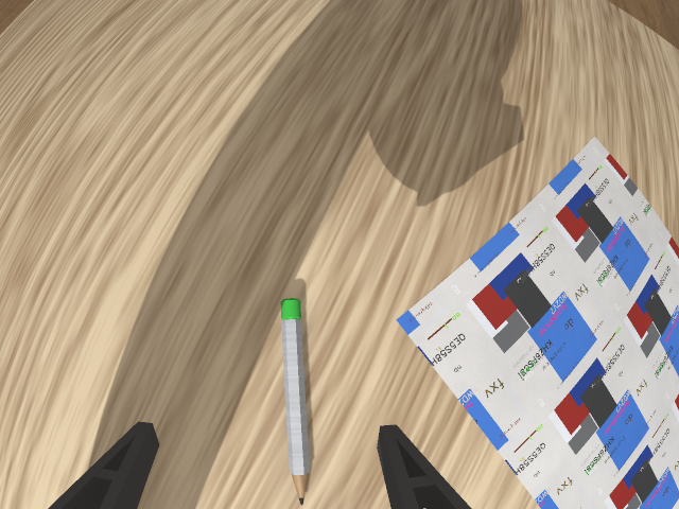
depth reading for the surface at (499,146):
21.6 cm
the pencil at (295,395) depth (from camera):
16.2 cm
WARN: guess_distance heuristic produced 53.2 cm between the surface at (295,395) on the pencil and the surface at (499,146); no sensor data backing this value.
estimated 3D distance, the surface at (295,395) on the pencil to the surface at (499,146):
19.1 cm
